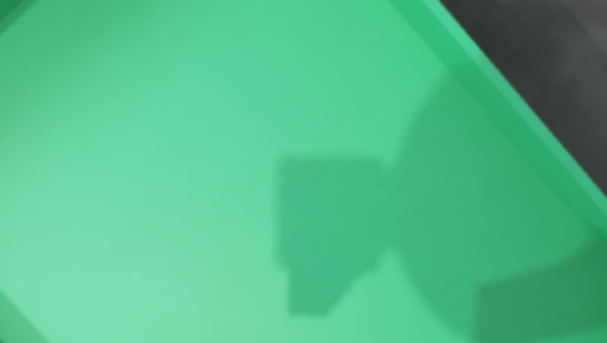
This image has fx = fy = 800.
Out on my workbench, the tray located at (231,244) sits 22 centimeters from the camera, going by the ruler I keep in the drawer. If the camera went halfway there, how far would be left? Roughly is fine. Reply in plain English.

That would be 11 centimeters.

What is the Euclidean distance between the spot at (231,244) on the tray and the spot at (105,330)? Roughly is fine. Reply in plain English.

A straight line from the spot at (231,244) on the tray to the spot at (105,330) would be 4 centimeters long.

